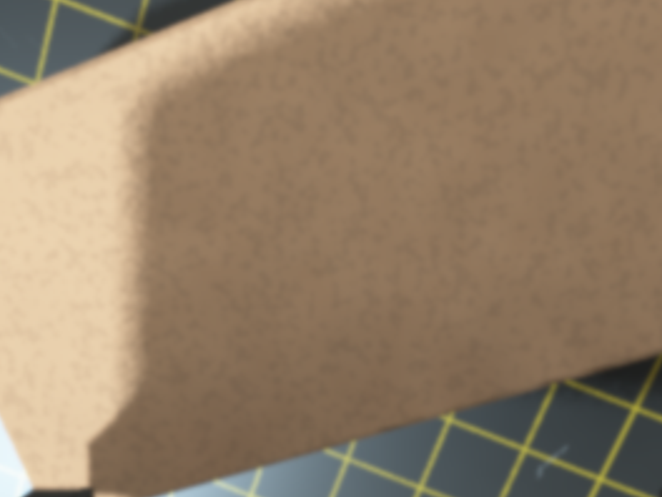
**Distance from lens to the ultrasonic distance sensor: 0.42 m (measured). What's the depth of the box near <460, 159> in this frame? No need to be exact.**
Approximately 0.1 m

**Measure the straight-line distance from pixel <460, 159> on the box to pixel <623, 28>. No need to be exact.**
Approximately 0.02 m

